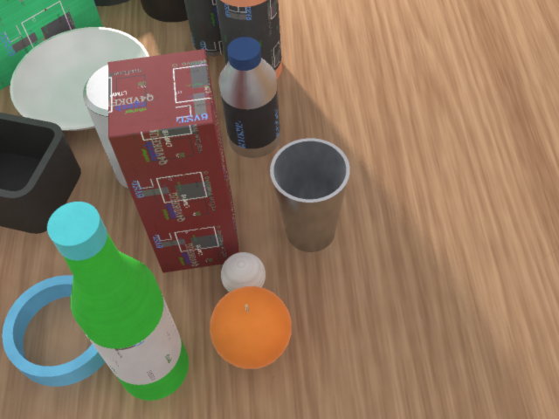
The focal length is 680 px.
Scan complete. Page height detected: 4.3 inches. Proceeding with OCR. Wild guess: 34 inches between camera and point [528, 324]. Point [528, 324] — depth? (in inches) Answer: 23.1
